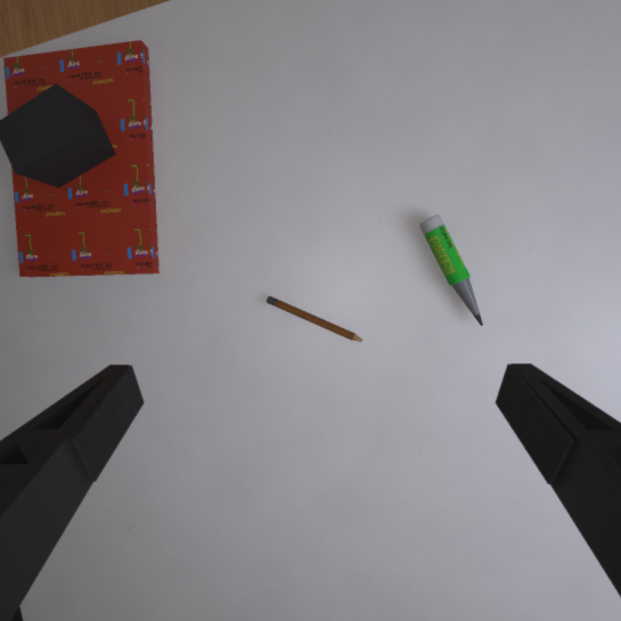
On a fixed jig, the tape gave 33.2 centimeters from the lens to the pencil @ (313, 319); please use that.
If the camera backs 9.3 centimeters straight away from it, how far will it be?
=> That comes to 42.5 centimeters.
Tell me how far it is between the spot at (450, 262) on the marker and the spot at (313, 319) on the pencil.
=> It comes to 13.3 centimeters.
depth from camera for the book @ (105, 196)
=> Depth: 34.7 centimeters.
